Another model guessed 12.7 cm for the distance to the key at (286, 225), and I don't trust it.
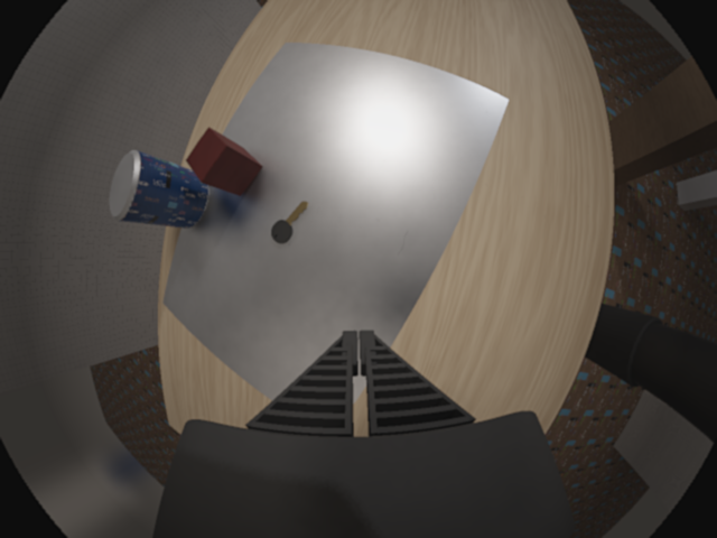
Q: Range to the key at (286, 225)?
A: 22.9 cm or so.
